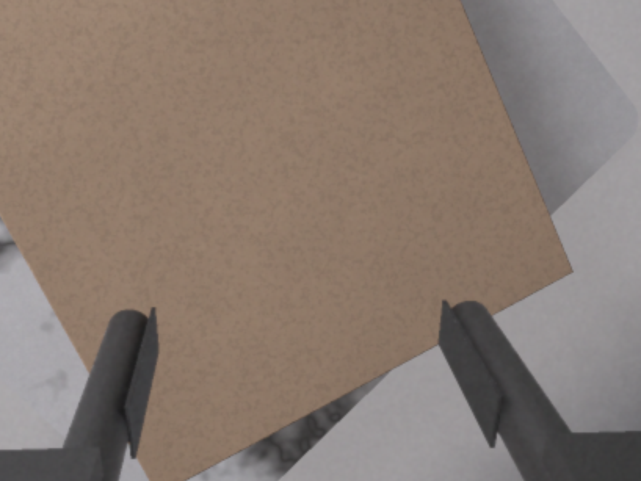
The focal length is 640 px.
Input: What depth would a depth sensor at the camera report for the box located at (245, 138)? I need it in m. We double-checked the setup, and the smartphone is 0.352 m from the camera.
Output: 0.213 m
